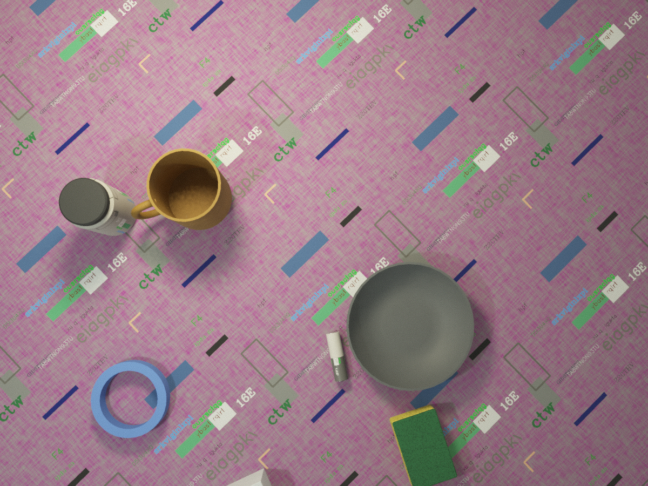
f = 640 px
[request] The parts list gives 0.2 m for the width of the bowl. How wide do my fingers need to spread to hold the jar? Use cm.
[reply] Roughly 7.2 centimetres
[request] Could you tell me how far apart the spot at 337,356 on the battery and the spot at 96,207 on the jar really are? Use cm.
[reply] Roughly 42.9 centimetres
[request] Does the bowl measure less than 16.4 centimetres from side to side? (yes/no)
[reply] No
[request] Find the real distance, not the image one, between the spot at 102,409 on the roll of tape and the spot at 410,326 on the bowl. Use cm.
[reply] Roughly 50.5 centimetres
